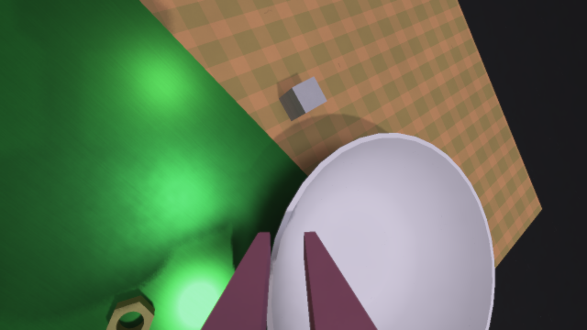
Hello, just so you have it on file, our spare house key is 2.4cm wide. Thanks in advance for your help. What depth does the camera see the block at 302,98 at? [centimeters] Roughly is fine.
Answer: 18cm
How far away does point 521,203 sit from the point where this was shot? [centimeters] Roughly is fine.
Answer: 32cm
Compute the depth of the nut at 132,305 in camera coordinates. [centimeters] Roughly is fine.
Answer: 14cm
